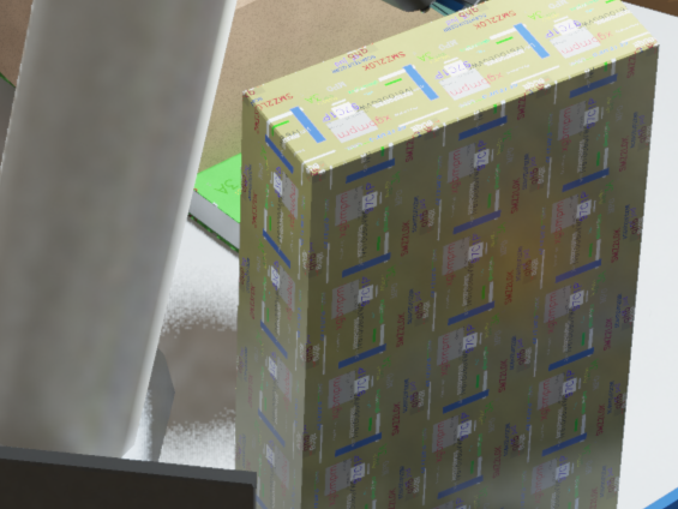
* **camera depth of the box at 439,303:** 2.44 m
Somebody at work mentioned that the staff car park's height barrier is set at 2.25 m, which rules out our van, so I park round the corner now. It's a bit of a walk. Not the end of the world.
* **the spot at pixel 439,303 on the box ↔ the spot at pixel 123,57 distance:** 0.3 m
